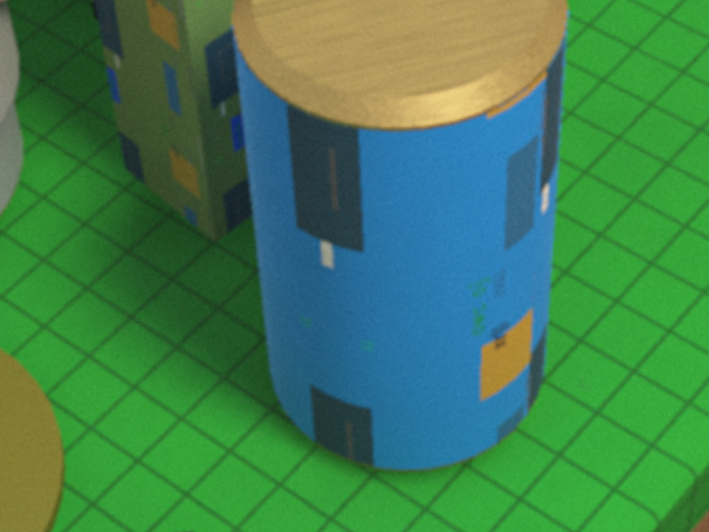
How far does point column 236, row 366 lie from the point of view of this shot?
48.8 cm, roughly.

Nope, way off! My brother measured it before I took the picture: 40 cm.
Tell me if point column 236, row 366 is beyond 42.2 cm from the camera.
No.

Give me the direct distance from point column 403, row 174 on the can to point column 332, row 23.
I get 2.7 cm.

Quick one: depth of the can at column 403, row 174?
That's 31.5 cm.

